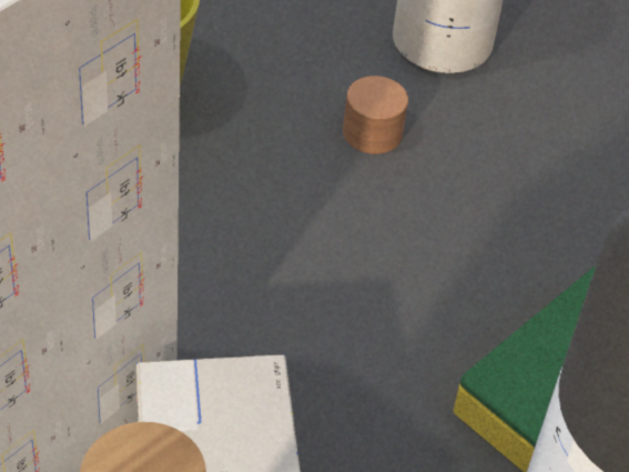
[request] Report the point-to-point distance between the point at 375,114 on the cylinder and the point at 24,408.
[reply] Approximately 302 millimeters.
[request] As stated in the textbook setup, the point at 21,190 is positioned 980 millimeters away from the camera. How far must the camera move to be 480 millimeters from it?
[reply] 500 millimeters.
